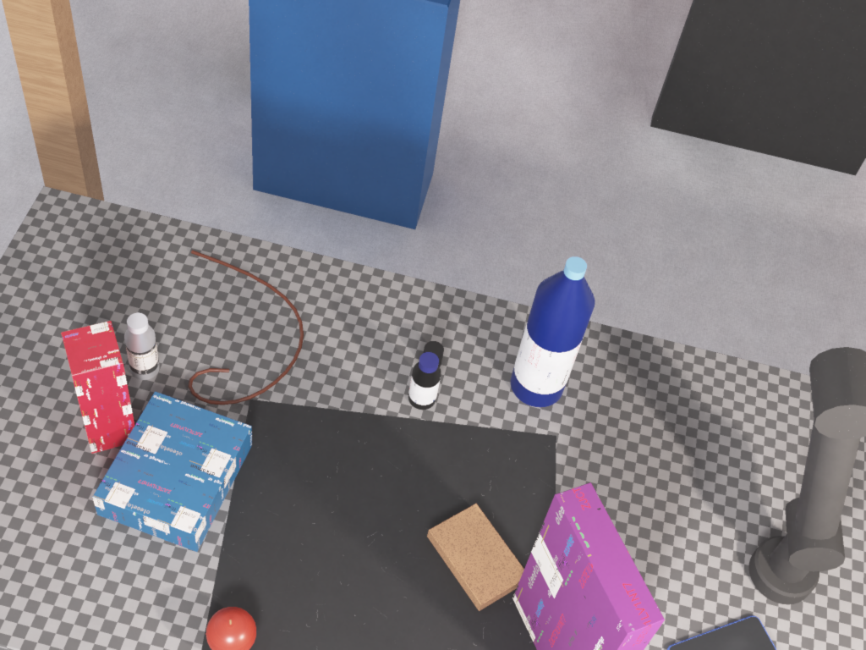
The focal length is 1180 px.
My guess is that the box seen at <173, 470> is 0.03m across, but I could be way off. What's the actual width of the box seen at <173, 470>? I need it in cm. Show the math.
Distance from the camera: about 170.0 cm
Opposite edges: (124, 444), (225, 496)
Size in pixels = sqrt((225 - 124)^2 + (496 - 444)^2) = 114 px
Actual size = distance from the camera * size in pixels / focal length = 170.0 * 114 / 1180 = 16.4 cm
